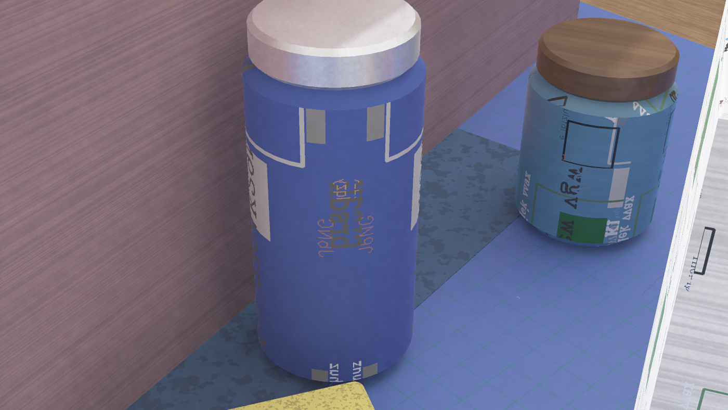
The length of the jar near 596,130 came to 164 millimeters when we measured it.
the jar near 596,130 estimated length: 164 millimeters.
